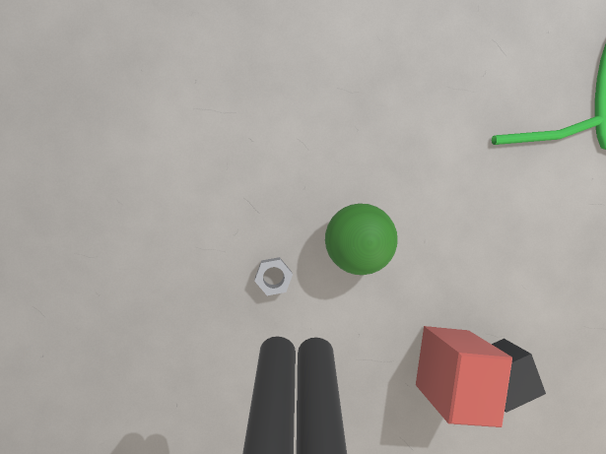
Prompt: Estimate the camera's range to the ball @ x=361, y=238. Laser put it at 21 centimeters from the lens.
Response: The camera is 21 centimeters from the ball @ x=361, y=238.

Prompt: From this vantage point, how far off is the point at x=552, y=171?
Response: Depth: 26.2 centimeters.

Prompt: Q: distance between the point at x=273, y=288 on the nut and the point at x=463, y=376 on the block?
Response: Straight line: 11.3 centimeters.

